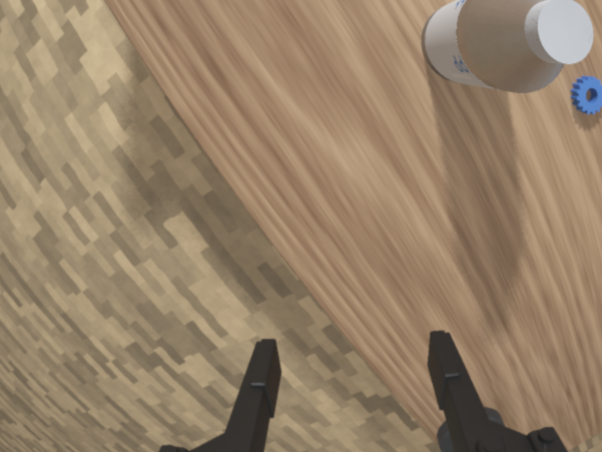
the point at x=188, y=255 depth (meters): 1.292
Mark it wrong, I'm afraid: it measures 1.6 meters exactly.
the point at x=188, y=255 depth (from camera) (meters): 1.6
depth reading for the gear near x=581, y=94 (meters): 0.329
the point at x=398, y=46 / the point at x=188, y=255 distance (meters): 1.401
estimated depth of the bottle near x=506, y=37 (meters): 0.192
